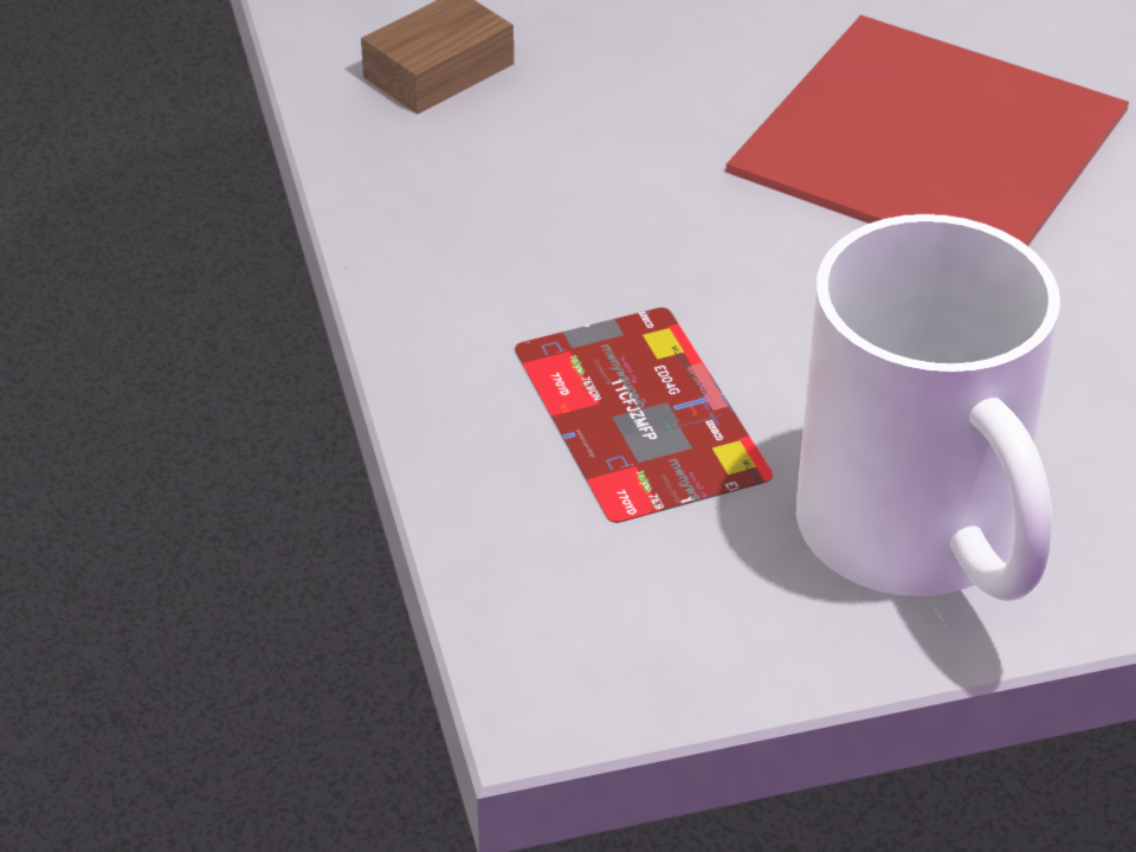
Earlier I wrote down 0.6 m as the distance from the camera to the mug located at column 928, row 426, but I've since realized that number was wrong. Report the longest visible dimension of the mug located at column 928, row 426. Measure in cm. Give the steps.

Distance from the camera ≈ 71.2 cm
Endpoints: (920, 595), (939, 215)
Size in the image = sqrt((939 - 920)^2 + (595 - 215)^2) = 380 px
Focal length ≈ 2490 px
True size = distance from the camera * size in the image / focal length = 71.2 * 380 / 2490 = 10.9 cm
